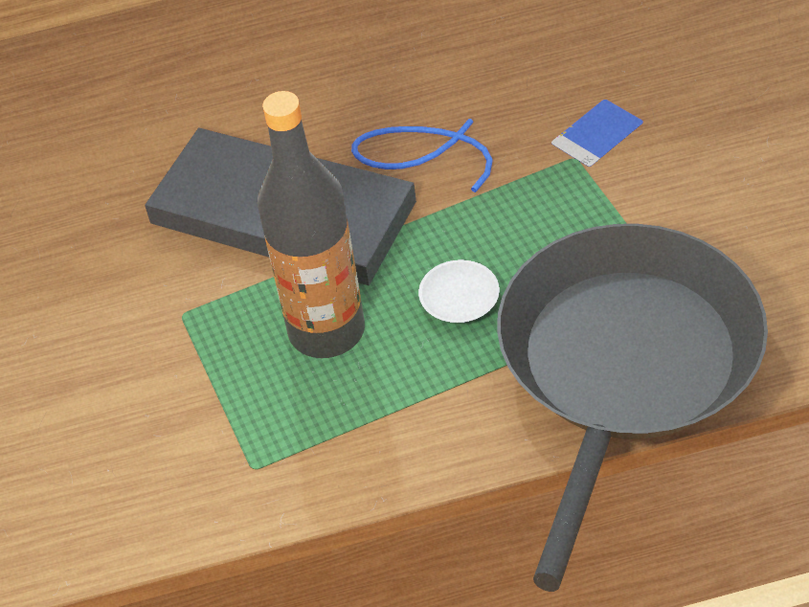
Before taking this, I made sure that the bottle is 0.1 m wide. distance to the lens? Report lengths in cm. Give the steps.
True span = 10.0 cm (from the question)
Endpoints: (265, 232), (345, 216)
Apparent span = sqrt((345 - 265)**2 + (232 - 216)**2) = 82 px
Focal length ~ 1560 px
Depth = focal length * true span / apparent span = 1560 * 10.0 / 82 = 190.2 cm
